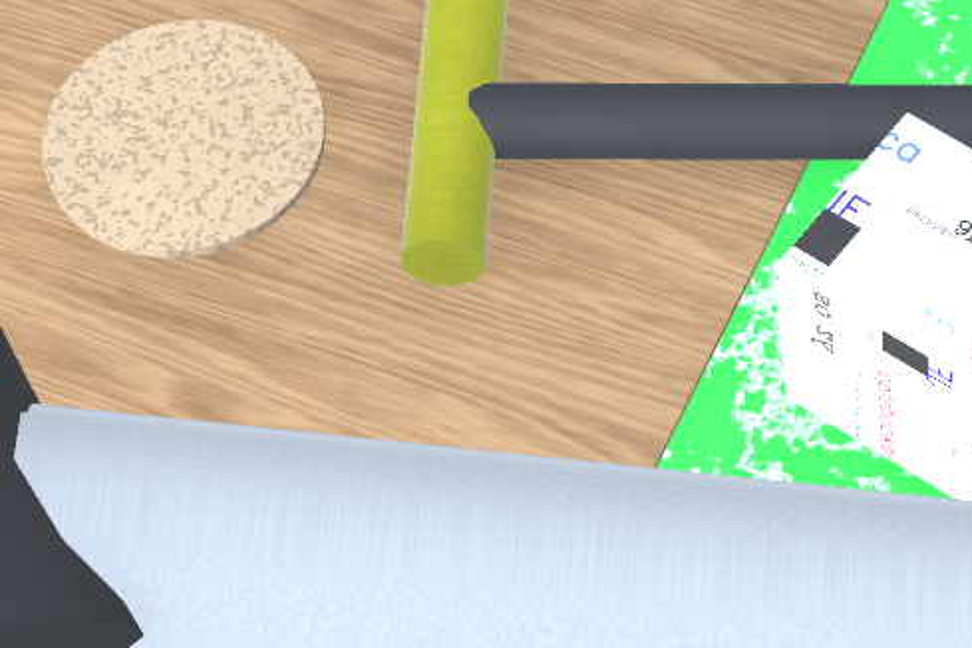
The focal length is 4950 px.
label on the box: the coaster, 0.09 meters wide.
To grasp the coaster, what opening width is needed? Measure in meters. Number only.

0.09

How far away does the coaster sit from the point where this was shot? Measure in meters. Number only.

1.6

